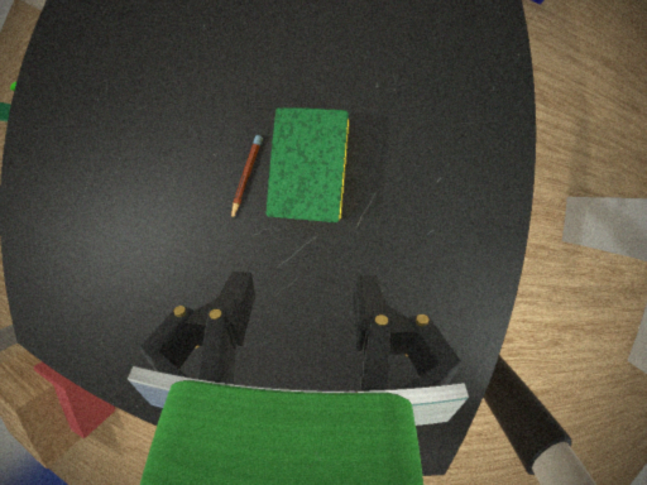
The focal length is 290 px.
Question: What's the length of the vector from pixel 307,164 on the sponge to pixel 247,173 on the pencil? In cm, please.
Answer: About 7.1 centimetres

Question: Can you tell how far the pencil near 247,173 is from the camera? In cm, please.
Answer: About 26.8 centimetres

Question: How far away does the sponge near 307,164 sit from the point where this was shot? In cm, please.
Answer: About 23.2 centimetres

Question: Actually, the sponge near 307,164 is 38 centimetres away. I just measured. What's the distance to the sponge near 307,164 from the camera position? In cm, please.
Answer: 38 centimetres

